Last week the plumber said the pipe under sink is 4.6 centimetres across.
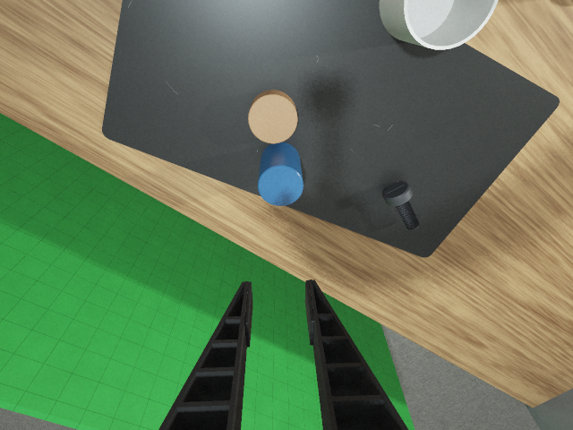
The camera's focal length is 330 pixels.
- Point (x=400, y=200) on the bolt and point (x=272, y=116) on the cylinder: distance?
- 20.3 centimetres
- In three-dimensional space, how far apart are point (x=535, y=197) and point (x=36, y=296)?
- 87.6 centimetres
